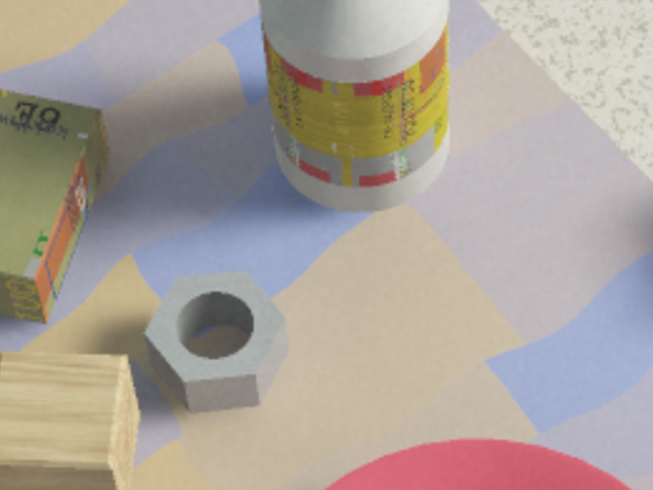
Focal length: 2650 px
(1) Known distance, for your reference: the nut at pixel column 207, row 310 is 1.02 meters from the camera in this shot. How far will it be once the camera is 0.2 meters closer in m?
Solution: 0.82 meters
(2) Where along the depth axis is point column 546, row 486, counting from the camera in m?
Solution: 0.96 meters
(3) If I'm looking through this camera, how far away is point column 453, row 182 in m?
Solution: 1.06 meters
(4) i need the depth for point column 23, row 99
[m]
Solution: 1.05 meters
